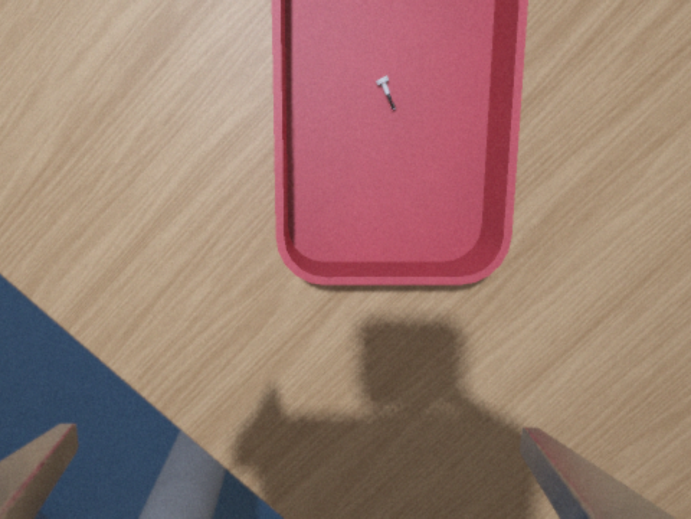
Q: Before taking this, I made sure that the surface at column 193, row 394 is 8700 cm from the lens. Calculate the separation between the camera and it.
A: About 37.6 cm, going by the photo. Is 8700 cm a typo?
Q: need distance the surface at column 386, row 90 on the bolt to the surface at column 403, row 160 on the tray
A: Roughly 4.4 cm.
